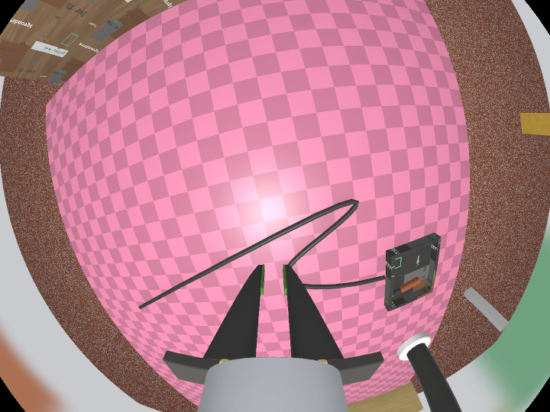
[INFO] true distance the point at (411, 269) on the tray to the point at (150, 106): 454 mm
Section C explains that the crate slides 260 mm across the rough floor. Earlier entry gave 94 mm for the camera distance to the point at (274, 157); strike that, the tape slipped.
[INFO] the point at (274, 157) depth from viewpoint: 227 mm
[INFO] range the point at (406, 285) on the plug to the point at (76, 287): 2744 mm
